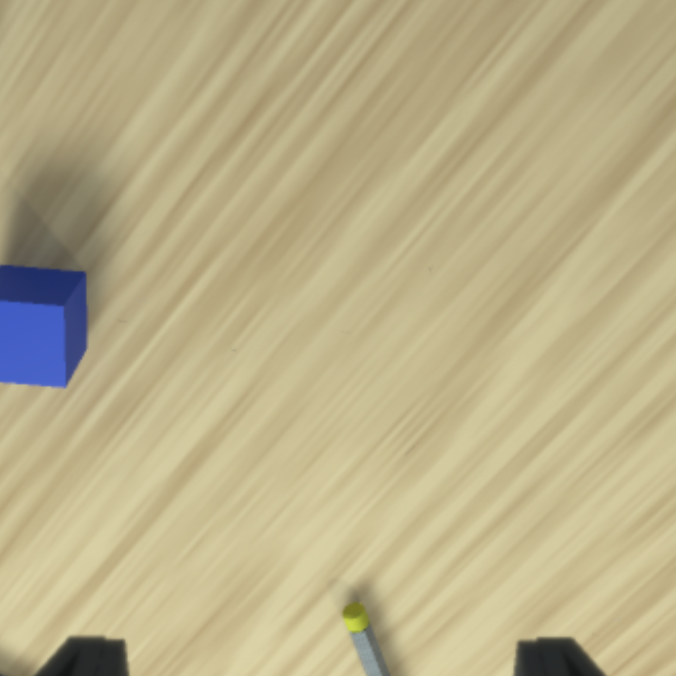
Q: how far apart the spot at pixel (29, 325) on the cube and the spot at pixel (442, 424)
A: ~15.5 cm.
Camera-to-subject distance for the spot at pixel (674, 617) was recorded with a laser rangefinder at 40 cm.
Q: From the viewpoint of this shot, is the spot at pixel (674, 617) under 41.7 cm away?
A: Yes.
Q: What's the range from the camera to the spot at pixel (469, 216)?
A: ~33 cm.
